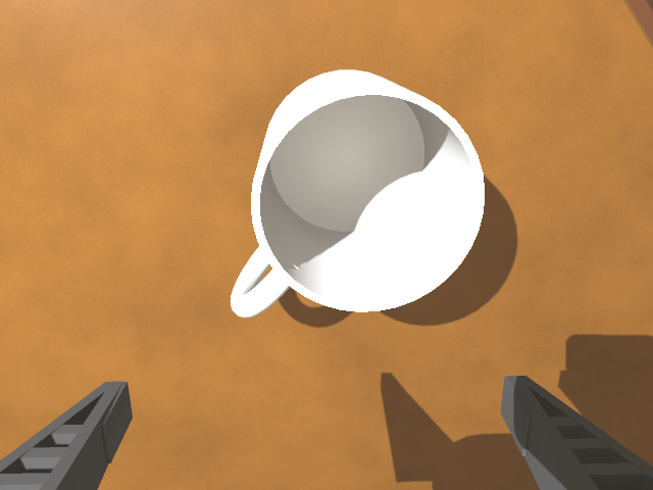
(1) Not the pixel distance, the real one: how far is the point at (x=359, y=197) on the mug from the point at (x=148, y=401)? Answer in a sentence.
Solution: In the real scene, the point at (x=359, y=197) on the mug and the point at (x=148, y=401) are separated by 17 centimetres, point to point.
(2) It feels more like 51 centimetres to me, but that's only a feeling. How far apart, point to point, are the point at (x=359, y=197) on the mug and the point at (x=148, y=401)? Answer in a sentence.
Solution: The straight-line distance between the point at (x=359, y=197) on the mug and the point at (x=148, y=401) is 17 centimetres.
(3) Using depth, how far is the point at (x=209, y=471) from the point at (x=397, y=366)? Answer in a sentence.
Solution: Taking depth into account, the point at (x=209, y=471) and the point at (x=397, y=366) are 13 centimetres apart.
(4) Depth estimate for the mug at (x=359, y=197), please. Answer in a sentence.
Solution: The camera sees the mug at (x=359, y=197) at a depth of 29 centimetres.
